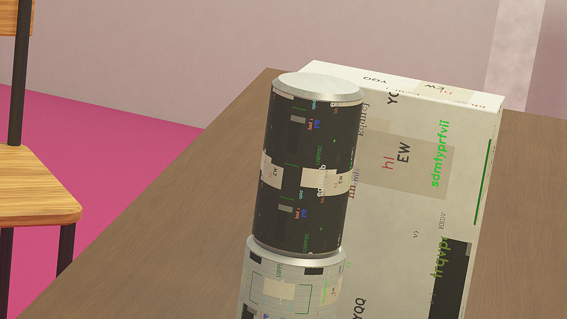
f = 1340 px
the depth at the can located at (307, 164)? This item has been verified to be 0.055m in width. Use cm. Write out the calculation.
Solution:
True span ≈ 5.5 cm (as stated)
Edges: (261, 158), (351, 171)
Span in pixels = √((351 − 261)² + (171 − 158)²) = 91 px
Depth = focal length × true span / span in pixels = 1340 × 5.5 / 91 = 81.0 cm
